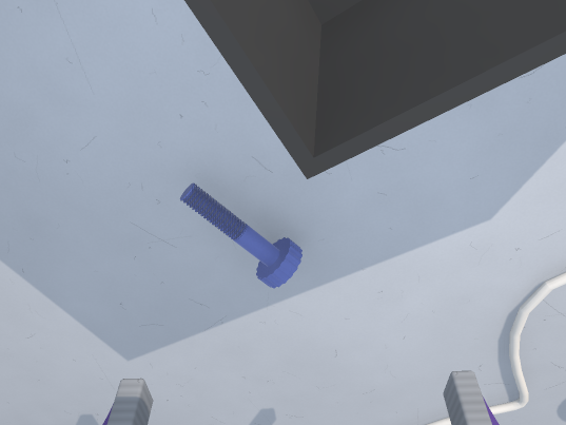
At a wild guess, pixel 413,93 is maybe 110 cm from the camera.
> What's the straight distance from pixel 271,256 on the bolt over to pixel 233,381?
about 10.3 cm
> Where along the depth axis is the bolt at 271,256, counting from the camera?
about 16.9 cm
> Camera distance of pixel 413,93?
about 6.4 cm
